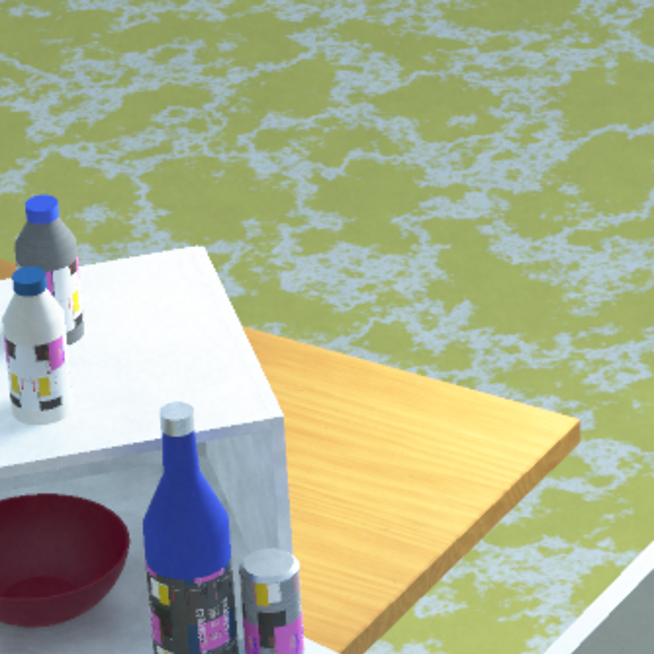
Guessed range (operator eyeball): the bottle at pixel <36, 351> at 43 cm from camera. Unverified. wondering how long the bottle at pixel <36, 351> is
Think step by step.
Depth ≈ 423.1 cm
Edge pixels: (28, 266), (43, 424)
Size in pixels = sqrt((43 - 28)^2 + (424 - 266)^2) = 159 px
Focal length ≈ 4800 px
Physical size = depth * size in pixels / focal length = 423.1 * 159 / 4800 = 14.0 cm
